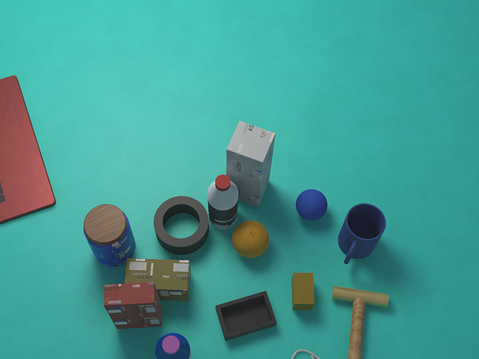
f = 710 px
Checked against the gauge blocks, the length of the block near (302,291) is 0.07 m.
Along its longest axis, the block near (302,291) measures 0.07 m.
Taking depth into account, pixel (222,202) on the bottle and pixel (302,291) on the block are 0.23 m apart.
